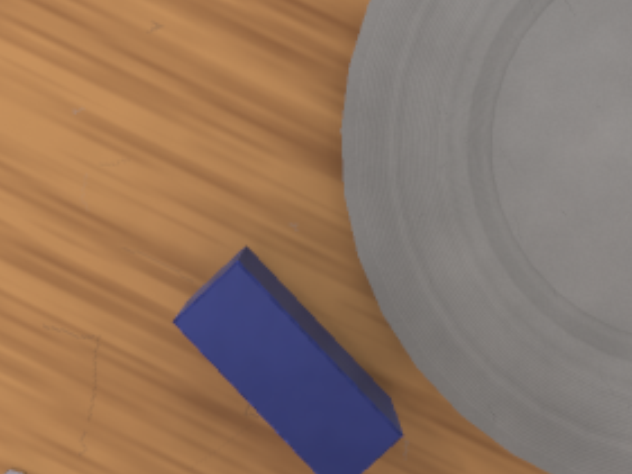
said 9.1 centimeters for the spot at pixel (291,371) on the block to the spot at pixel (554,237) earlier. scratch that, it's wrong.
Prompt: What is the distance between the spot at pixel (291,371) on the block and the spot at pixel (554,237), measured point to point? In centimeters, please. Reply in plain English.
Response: 7.6 centimeters

